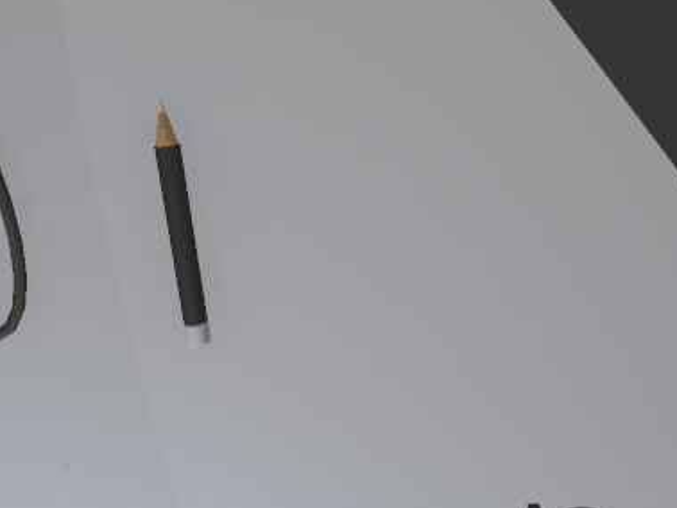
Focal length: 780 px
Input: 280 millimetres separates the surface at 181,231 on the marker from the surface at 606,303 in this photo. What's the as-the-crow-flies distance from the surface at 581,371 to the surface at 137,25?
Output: 363 millimetres
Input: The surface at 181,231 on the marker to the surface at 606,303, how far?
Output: 280 millimetres
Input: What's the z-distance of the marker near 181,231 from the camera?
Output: 476 millimetres
